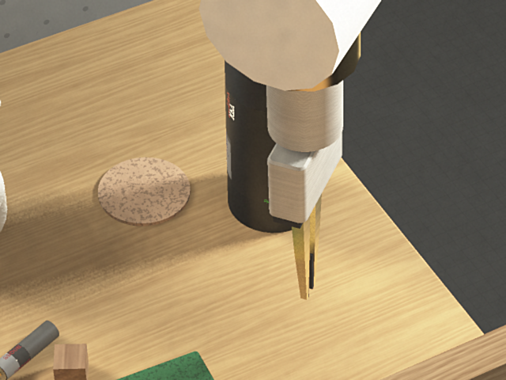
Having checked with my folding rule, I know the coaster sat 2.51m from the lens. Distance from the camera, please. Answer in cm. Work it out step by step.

Depth ≈ 251.0 cm (from the question)
No estimate is needed, so the answer is 251.0 cm.
